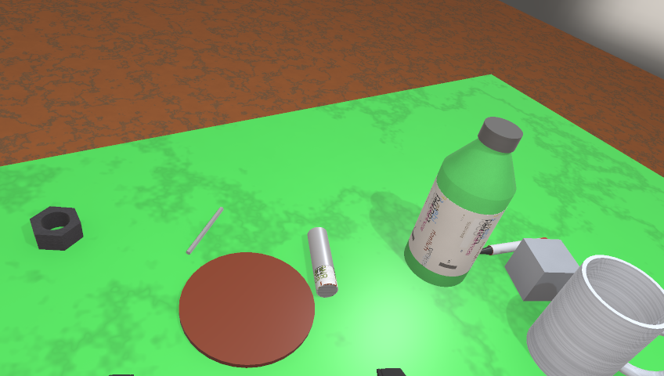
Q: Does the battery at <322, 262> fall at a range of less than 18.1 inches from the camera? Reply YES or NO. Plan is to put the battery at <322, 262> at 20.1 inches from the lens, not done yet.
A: YES.
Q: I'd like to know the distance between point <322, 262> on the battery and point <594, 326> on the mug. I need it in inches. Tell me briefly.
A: They're about 8.1 inches apart.
